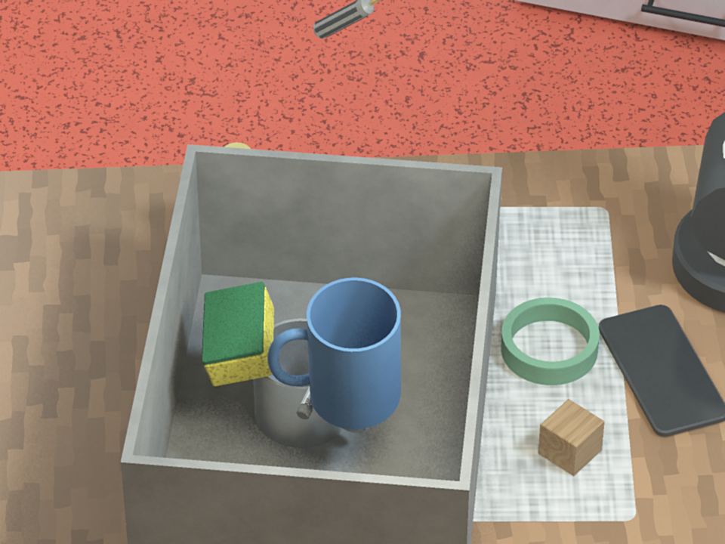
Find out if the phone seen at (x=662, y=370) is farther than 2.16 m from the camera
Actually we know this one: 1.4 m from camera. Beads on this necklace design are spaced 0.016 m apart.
no

